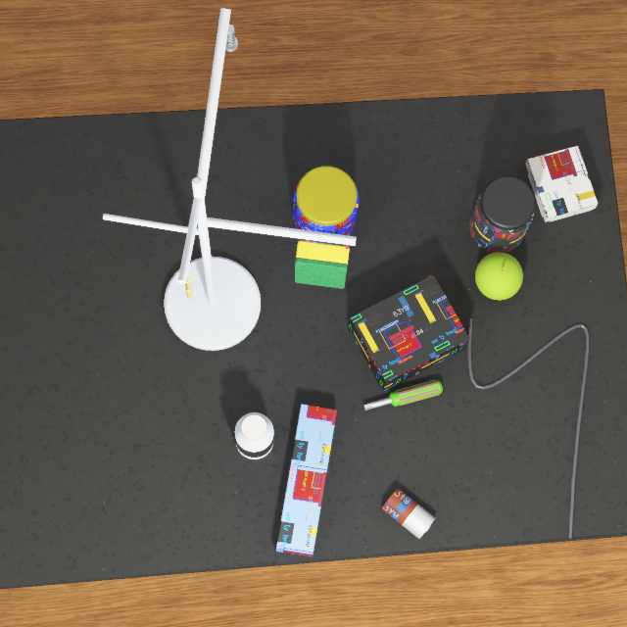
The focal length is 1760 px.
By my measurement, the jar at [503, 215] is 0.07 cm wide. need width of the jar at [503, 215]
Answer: I think there's been a mix-up: it looks like 0.07 m, not 0.07 cm.
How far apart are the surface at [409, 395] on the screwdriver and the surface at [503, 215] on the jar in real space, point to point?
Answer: 0.26 m
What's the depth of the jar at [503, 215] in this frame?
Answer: 2.2 m
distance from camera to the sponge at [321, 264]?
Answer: 1.92 m
